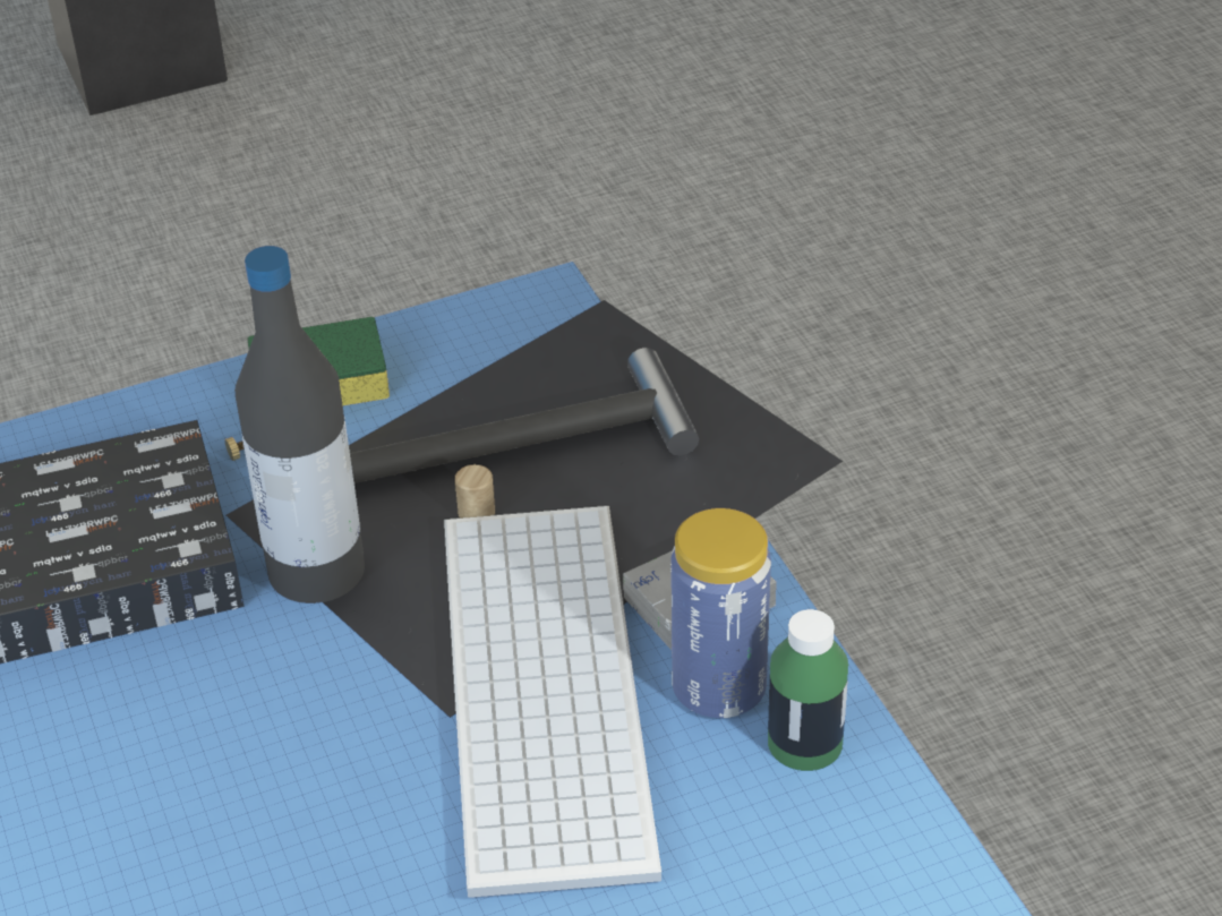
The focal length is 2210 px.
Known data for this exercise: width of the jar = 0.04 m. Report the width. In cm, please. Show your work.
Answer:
Physical span: about 4.0 cm (from the question)
There's nothing to calculate: the width is 4.0 cm.
